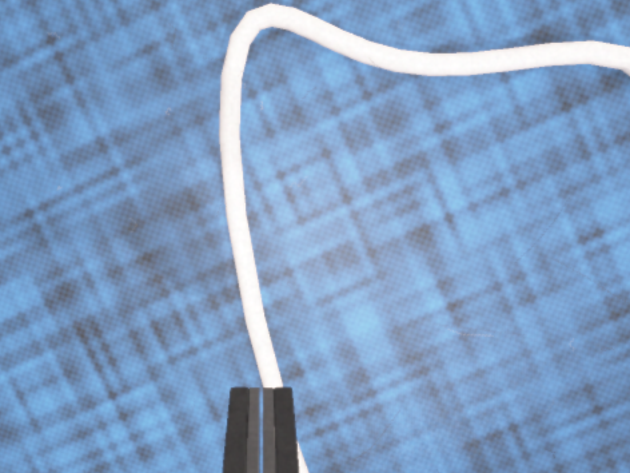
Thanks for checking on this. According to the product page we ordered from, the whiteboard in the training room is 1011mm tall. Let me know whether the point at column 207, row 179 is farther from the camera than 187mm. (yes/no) no
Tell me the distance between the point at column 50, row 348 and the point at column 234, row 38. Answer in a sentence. It comes to 121mm.
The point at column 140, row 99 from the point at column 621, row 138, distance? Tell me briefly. Roughly 155mm.
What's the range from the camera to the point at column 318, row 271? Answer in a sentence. The camera is 154mm from the point at column 318, row 271.
